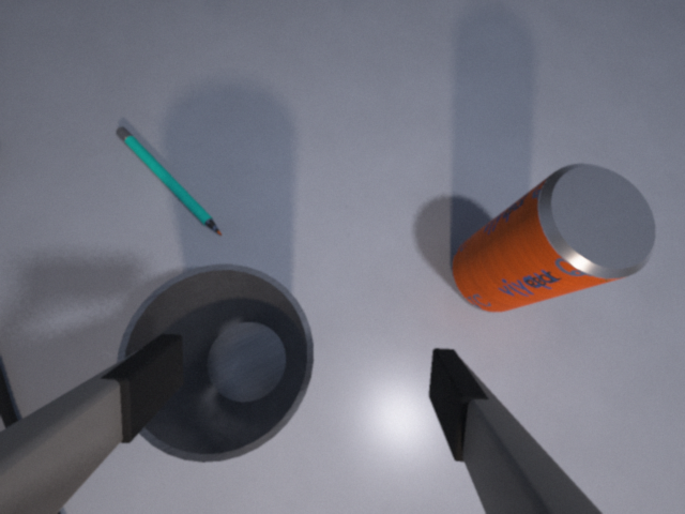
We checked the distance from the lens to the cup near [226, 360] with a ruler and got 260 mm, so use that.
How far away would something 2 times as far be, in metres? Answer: 0.52
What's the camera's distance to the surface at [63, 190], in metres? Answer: 0.286
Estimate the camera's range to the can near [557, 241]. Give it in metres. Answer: 0.186
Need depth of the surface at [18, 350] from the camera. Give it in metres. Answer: 0.25
